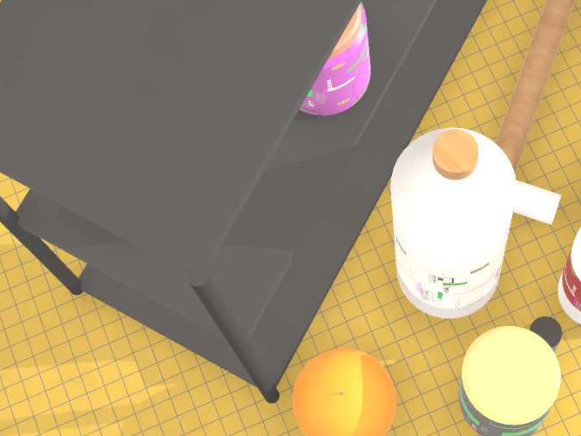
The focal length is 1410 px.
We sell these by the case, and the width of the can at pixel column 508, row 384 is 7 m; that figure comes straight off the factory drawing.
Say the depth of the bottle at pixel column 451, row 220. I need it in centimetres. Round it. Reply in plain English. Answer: The depth is 96 centimetres.
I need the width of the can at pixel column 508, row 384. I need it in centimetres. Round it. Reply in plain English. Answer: That 7 m doesn't fit this picture. I'd estimate 7 centimetres.
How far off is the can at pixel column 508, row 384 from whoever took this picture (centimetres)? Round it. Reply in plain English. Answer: Roughly 106 centimetres from the viewpoint.
